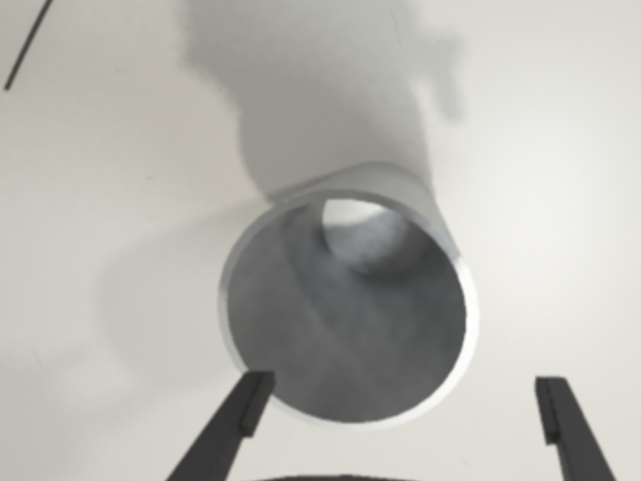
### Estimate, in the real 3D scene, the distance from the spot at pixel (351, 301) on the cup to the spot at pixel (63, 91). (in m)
About 0.17 meters

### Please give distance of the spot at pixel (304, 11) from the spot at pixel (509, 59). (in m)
About 0.088 meters

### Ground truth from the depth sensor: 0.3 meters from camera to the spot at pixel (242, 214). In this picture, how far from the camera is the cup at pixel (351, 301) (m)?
About 0.27 meters

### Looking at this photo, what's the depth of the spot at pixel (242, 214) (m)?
0.3 meters

